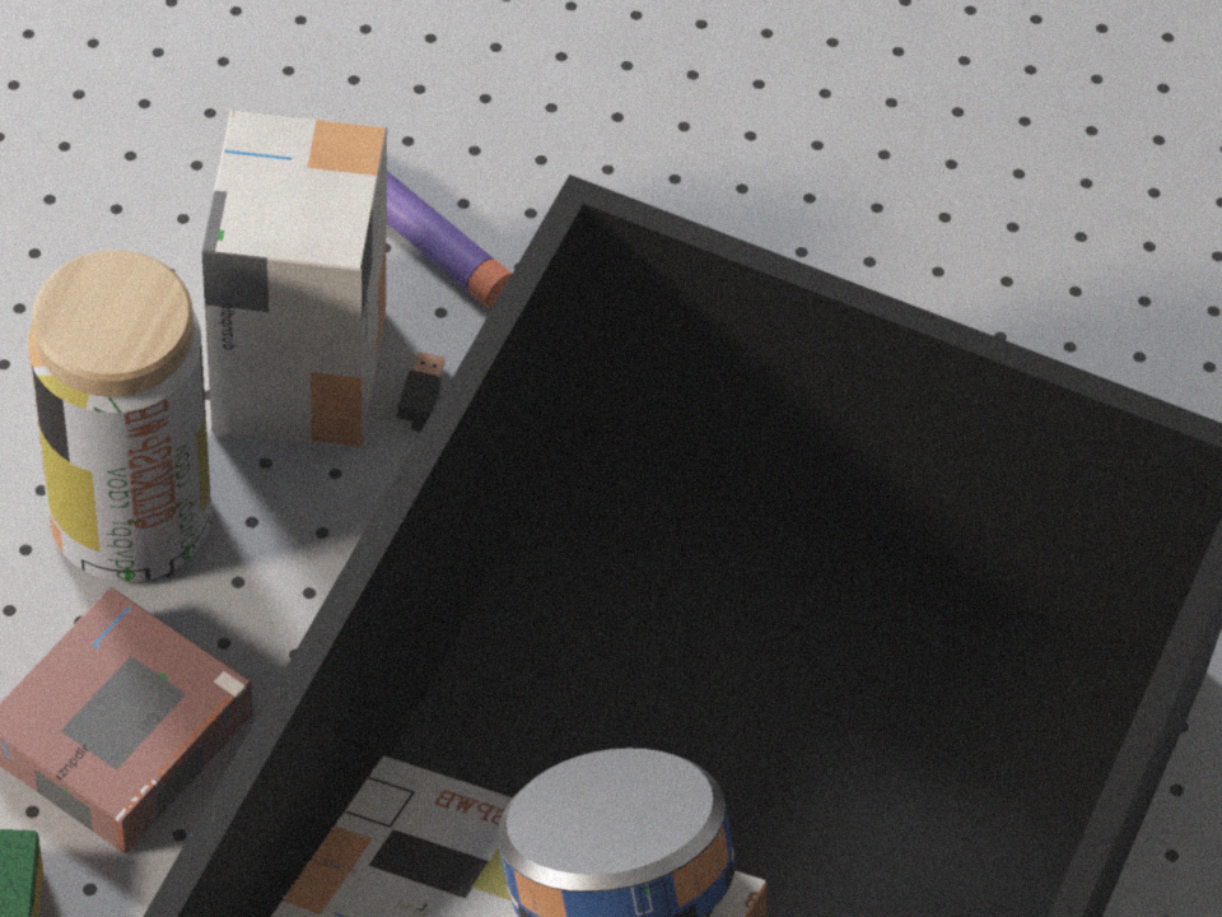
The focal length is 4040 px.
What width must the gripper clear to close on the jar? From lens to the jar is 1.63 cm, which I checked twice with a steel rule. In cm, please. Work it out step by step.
1.63 cm can't be right, so I'll go by the picture.
Depth ≈ 162.7 cm
Edge pixels: (38, 425), (205, 406)
Size in the image = √((205 - 38)² + (425 - 406)²) = 168 px
Real size = depth × size in the image / focal length = 162.7 × 168 / 4040 = 6.8 cm
